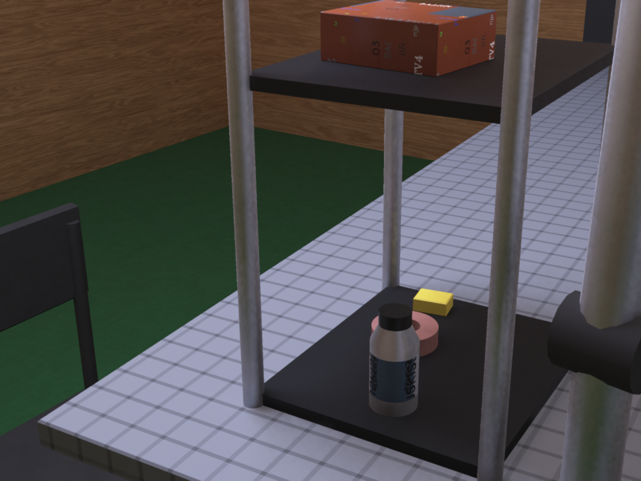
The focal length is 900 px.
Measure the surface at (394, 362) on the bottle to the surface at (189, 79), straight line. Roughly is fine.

448 cm.

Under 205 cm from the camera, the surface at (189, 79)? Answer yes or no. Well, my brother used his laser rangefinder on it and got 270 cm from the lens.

No.

